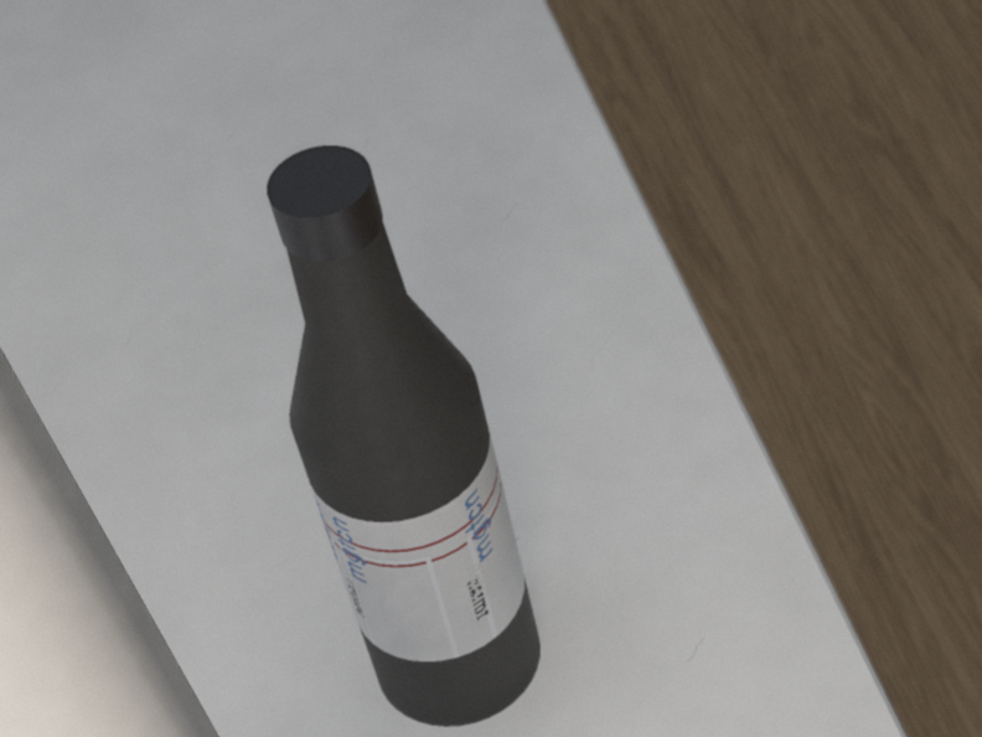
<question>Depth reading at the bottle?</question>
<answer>It's 66 centimeters away.</answer>
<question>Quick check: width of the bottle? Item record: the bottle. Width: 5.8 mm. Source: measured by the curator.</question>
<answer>About 5.8 centimeters, going by the photo. Is 5.8 mm a typo?</answer>
